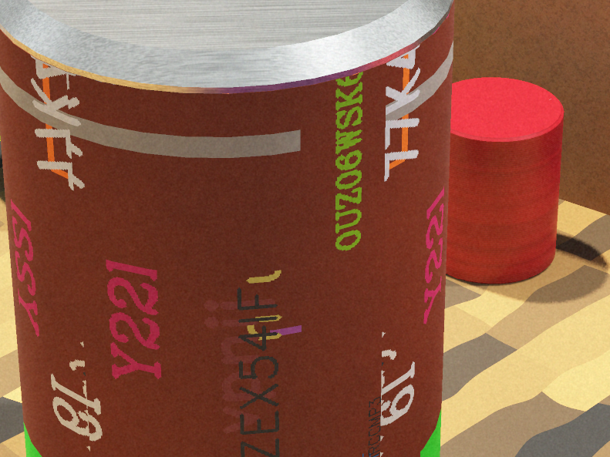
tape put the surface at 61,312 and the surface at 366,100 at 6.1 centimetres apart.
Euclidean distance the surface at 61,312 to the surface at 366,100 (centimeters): 6.1
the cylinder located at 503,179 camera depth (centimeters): 45.9
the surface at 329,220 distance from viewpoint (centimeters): 33.9
